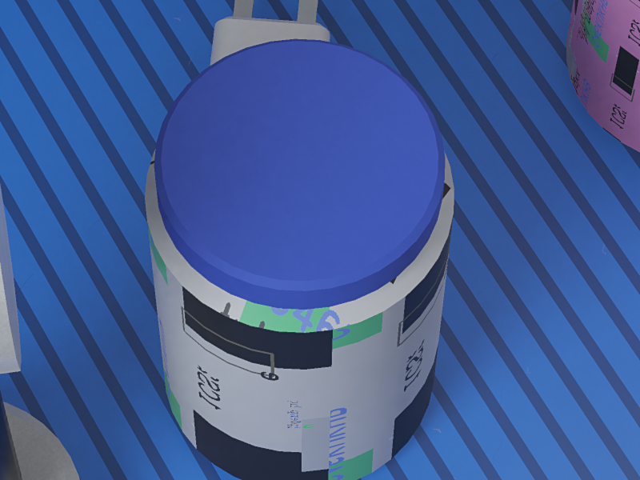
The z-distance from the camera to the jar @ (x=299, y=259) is 65.8 cm.
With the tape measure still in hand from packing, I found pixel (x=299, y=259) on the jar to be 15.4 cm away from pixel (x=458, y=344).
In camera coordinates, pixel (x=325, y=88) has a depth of 68.4 cm.
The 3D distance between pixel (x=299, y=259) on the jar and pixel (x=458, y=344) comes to 15.4 cm.
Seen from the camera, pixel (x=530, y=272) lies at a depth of 81.4 cm.
